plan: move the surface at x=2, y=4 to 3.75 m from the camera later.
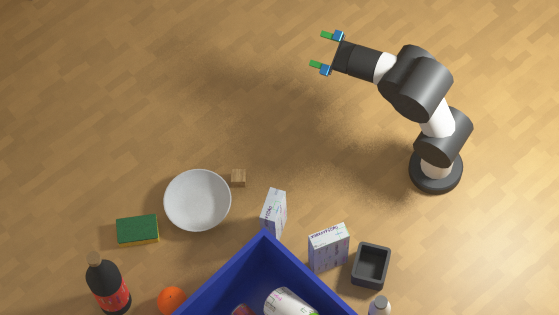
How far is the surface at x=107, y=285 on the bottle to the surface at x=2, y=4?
about 0.97 m
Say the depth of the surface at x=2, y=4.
about 2.99 m
